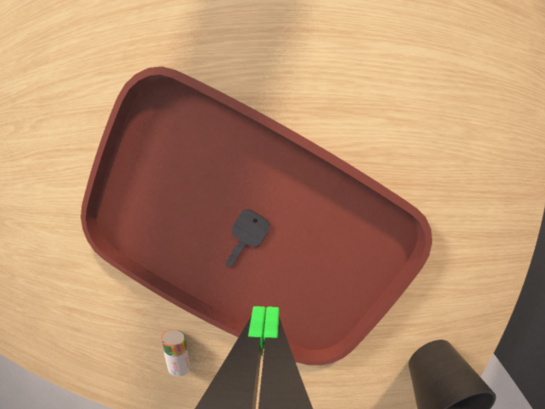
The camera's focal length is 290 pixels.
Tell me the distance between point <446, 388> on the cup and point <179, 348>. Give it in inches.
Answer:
10.3
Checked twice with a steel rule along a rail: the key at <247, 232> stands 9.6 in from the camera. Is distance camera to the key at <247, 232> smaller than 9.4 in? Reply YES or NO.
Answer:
NO
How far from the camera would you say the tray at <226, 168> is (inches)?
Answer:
9.2
